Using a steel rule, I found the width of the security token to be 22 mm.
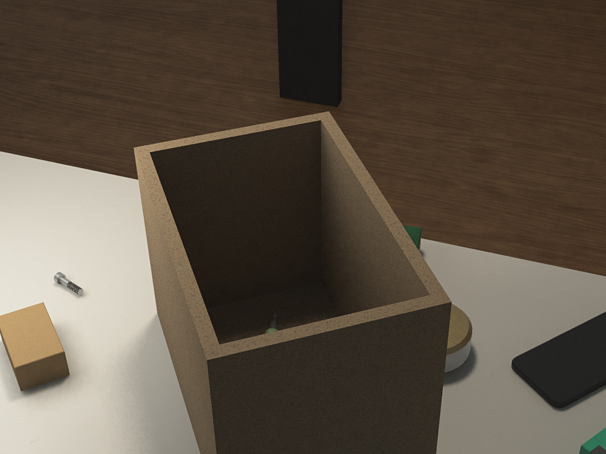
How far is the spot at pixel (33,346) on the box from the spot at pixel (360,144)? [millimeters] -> 1912 mm
